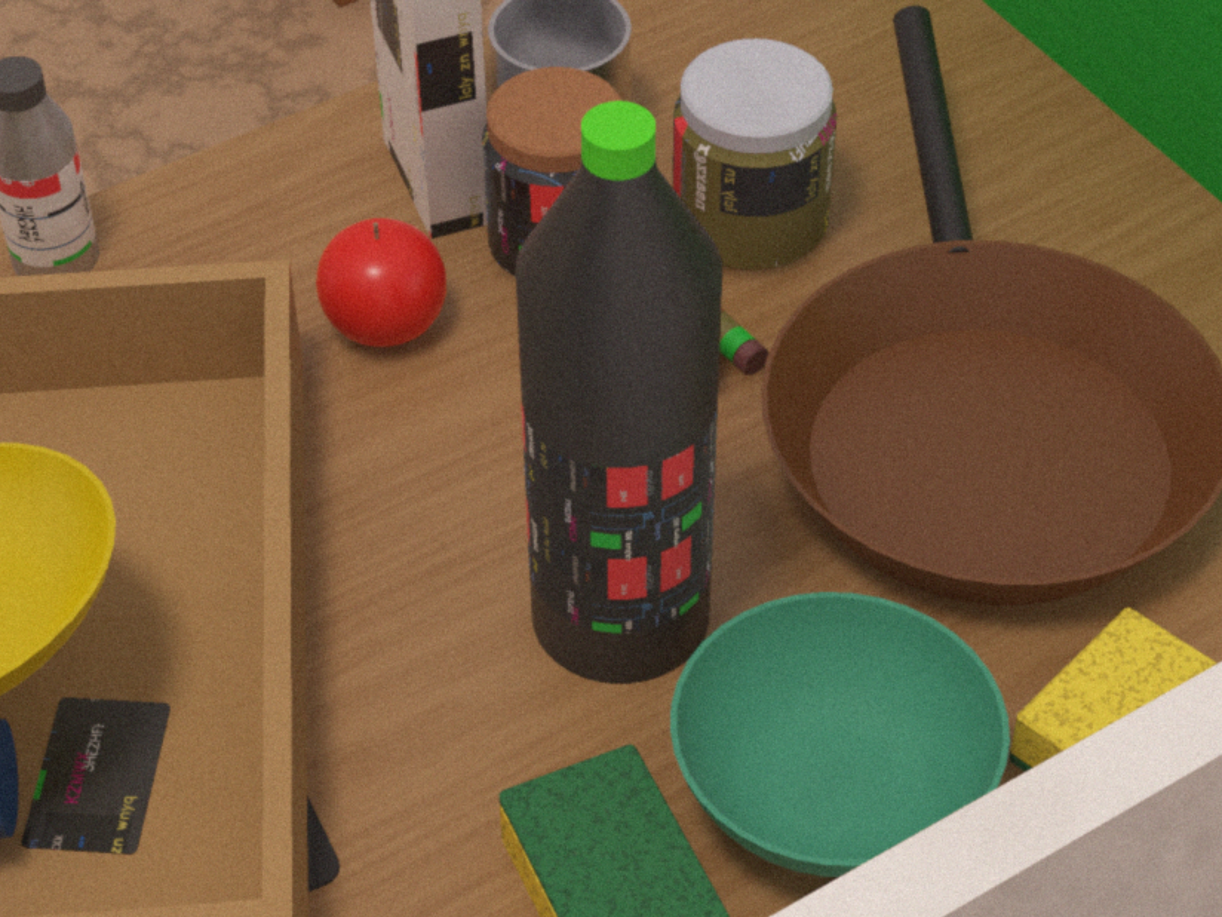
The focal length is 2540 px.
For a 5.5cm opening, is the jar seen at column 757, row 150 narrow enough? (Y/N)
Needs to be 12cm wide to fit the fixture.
N

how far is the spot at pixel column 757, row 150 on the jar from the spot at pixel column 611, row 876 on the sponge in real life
~43cm

